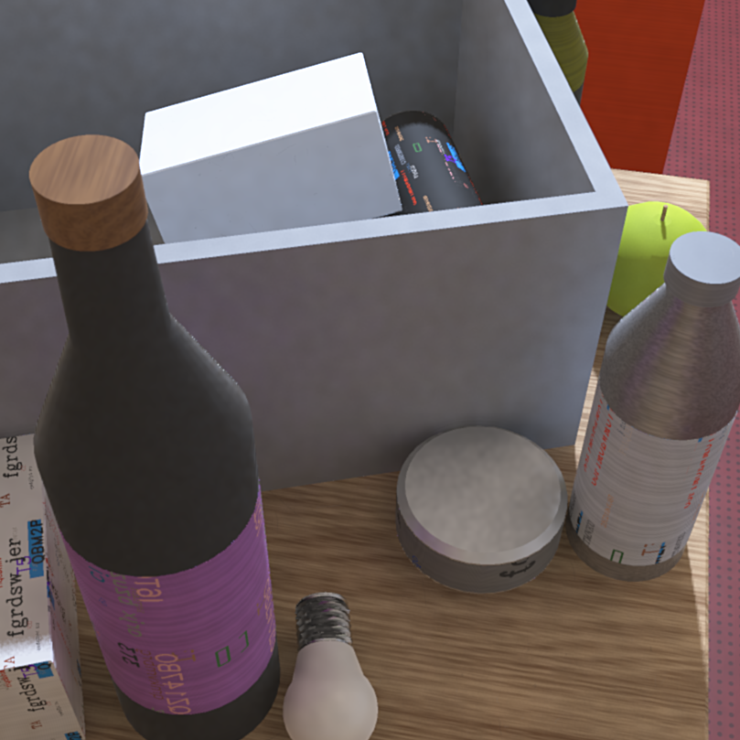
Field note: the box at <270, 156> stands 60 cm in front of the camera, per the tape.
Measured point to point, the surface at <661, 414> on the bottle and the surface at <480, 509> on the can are 12 cm apart.
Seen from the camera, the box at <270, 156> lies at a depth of 60 cm.
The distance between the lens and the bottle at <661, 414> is 50 cm.
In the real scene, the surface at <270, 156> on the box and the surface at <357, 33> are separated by 17 cm, point to point.
